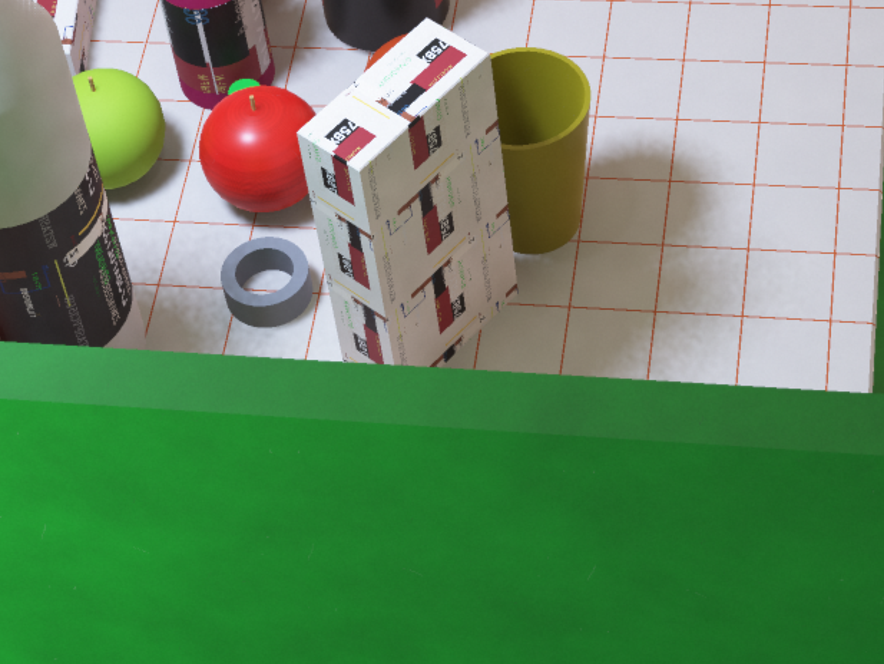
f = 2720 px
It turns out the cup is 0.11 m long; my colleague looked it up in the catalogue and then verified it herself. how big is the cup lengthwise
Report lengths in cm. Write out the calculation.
Physical size = 11.0 cm, as given
No estimate is needed, so the answer is 11.0 cm.
